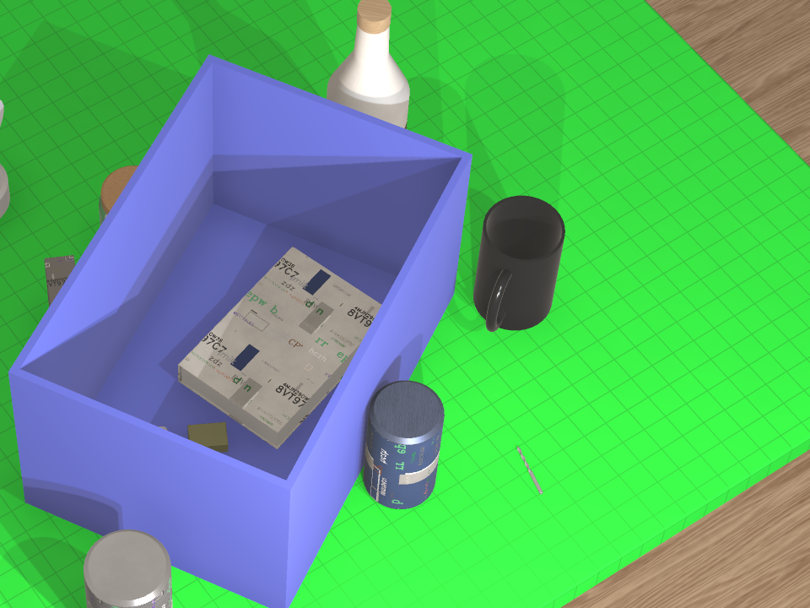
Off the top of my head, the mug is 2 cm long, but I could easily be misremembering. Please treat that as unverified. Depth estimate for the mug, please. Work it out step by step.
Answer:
Physical span ≈ 13.1 cm
Endpoints: (509, 330), (528, 196)
Apparent span = sqrt((528 - 509)^2 + (330 - 196)^2) = 135 px
Focal length ≈ 2580 px
Depth = focal length * physical span / apparent span = 2580 * 13.1 / 135 = 250.4 cm
